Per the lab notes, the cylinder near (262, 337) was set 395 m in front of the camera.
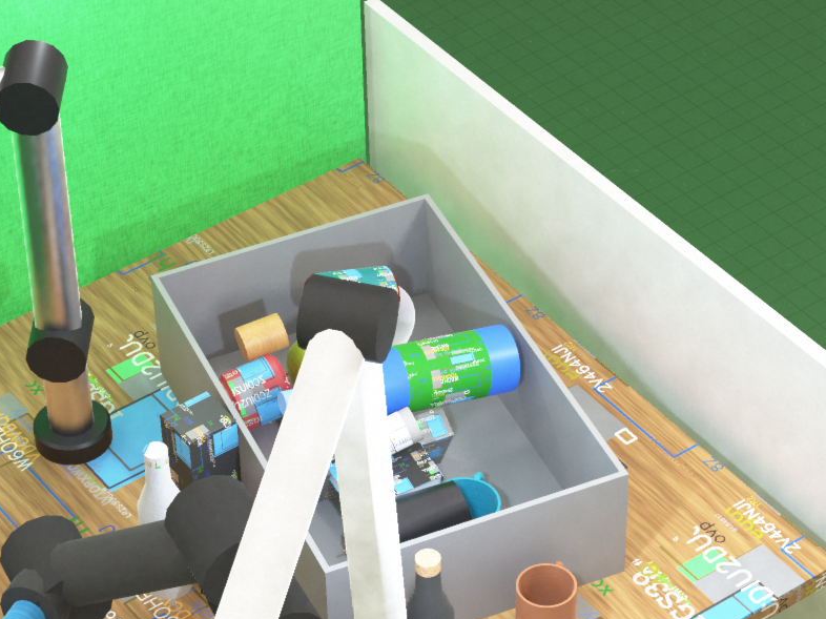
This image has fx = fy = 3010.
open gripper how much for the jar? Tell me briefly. Looks like 8 centimetres.
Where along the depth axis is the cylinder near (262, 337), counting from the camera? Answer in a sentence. 395 m can't be right. It looks like about 395 centimetres.
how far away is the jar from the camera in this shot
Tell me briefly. Roughly 392 centimetres.
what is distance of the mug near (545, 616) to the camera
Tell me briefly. Roughly 360 centimetres from the viewpoint.
